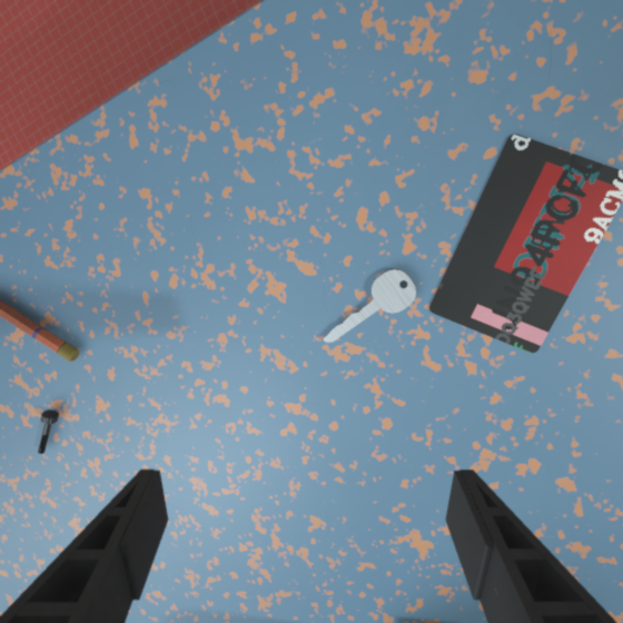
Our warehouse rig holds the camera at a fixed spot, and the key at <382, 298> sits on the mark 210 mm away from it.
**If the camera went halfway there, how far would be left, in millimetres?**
105

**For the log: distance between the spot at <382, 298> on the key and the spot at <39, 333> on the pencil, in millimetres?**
203

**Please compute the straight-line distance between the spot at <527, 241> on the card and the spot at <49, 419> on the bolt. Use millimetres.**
289

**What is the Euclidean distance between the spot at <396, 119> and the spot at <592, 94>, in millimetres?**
80

